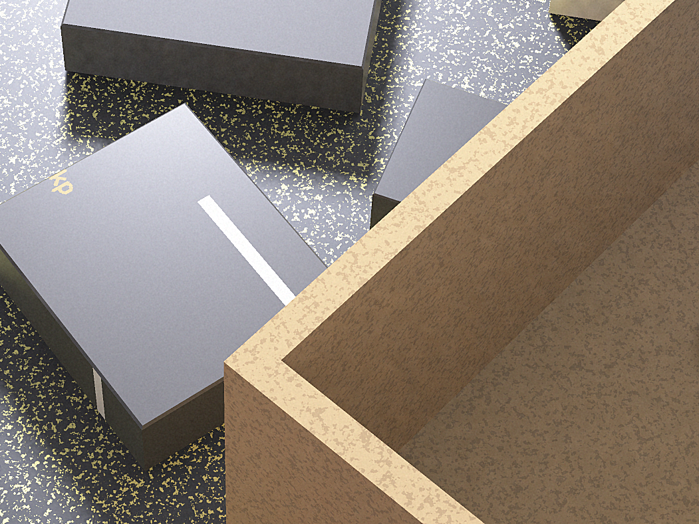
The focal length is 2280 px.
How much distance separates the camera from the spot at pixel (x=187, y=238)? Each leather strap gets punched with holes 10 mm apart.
689 mm
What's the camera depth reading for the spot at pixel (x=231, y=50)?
733 mm
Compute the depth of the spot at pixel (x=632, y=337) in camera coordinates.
703 mm
